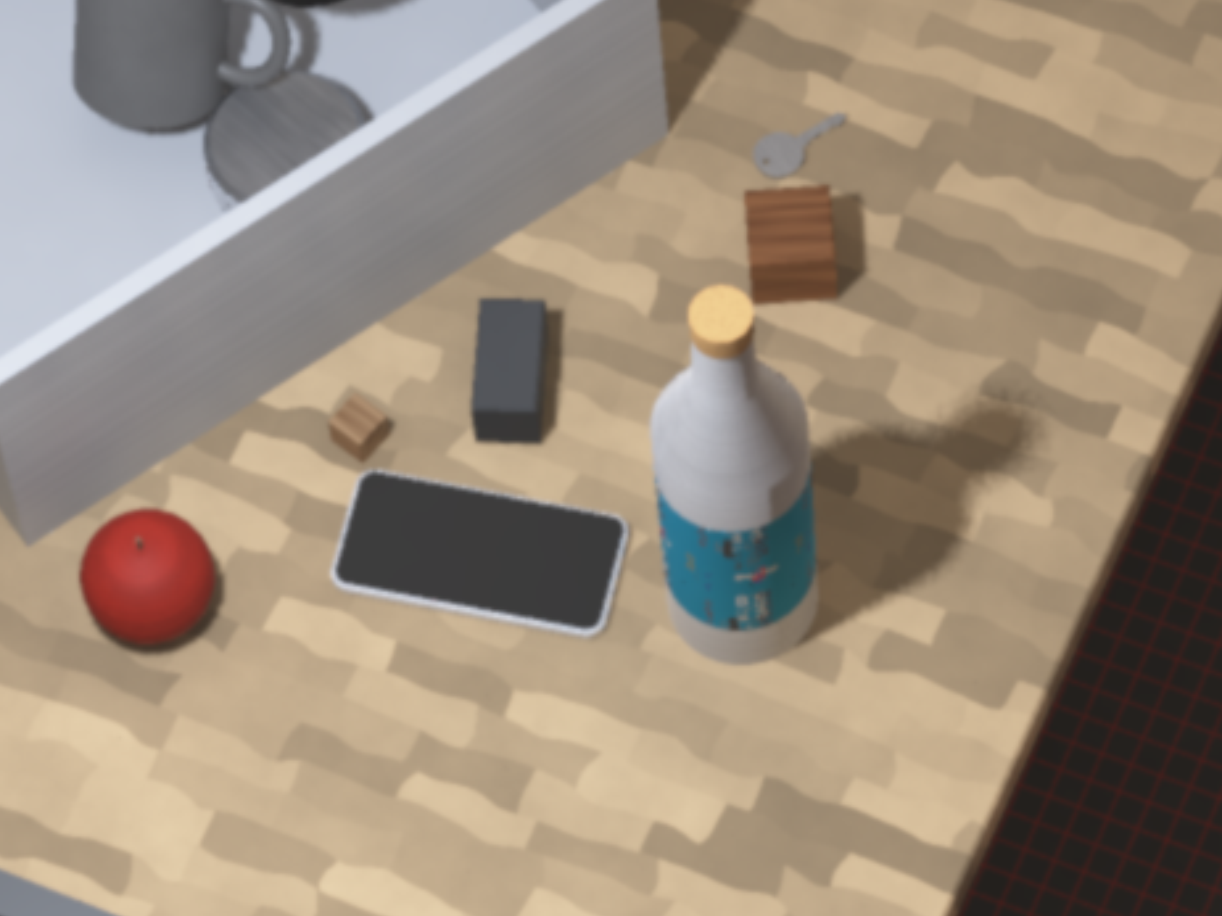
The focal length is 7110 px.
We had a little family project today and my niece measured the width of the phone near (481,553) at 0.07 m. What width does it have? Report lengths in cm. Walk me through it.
Real size ≈ 7.0 cm (from the question)
So the width is 7.0 cm.
